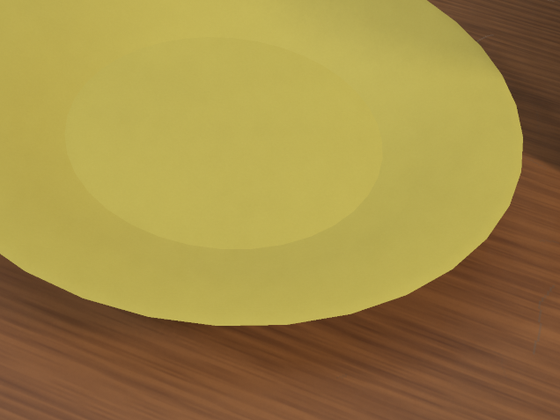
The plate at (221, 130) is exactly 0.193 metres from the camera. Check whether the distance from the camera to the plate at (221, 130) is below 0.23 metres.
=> Yes.
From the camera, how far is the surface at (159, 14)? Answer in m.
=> 0.218
